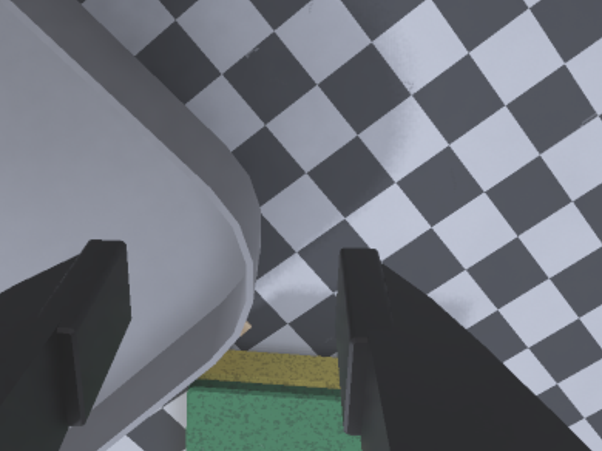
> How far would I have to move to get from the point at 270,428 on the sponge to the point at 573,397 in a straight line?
I get 115 millimetres.
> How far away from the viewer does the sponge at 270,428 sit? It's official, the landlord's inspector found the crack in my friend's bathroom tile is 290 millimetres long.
It's about 230 millimetres away.
